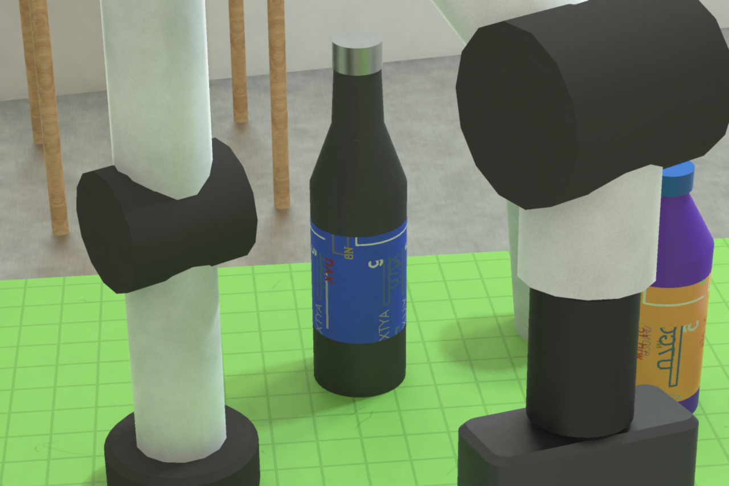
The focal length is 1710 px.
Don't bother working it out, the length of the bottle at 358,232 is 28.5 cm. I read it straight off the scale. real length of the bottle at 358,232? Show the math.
Actual size = 28.5 cm (as stated)
Answer: 28.5 cm
